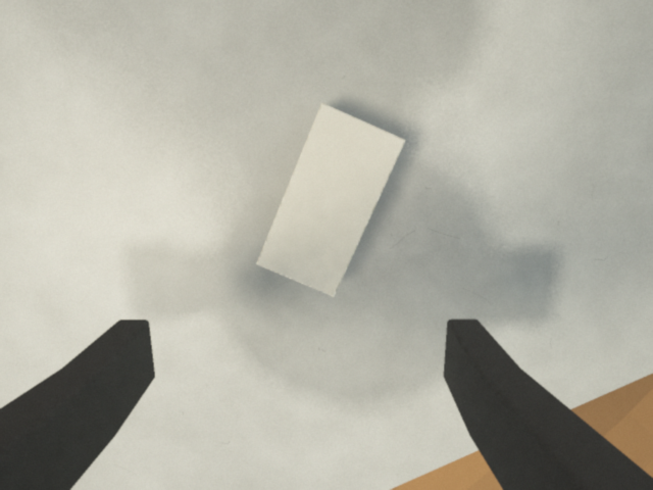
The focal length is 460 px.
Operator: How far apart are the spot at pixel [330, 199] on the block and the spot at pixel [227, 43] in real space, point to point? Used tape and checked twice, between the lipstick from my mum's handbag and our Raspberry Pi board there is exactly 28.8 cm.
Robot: 7.1 cm
